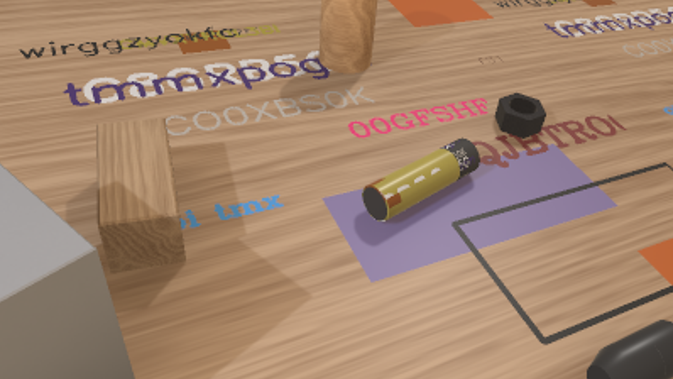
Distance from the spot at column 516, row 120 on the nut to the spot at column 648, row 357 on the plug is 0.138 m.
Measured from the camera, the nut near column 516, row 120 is 0.287 m away.
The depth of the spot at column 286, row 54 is 0.334 m.
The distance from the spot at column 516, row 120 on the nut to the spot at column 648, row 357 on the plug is 0.138 m.
